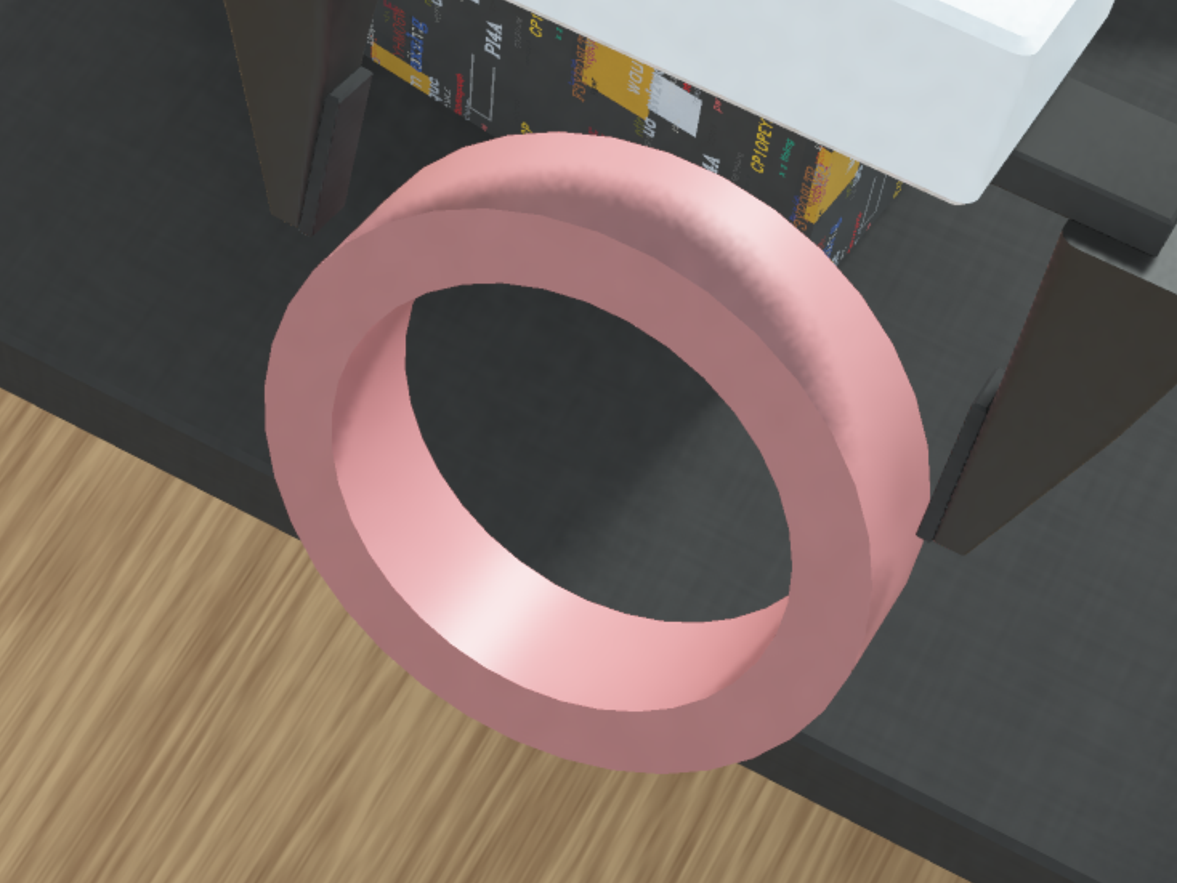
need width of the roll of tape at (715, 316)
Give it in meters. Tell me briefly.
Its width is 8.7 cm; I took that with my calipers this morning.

The true width of the roll of tape at (715, 316) is 0.087 m.

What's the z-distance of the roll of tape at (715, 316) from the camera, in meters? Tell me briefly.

The distance between the lens and the roll of tape at (715, 316) is 0.342 m.

